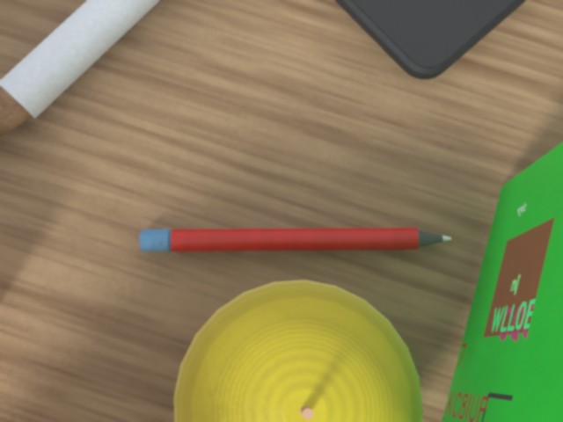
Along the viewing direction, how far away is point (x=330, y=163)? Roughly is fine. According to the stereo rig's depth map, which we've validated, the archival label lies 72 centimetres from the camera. 25 centimetres
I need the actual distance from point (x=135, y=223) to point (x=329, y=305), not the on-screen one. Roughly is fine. 9 centimetres
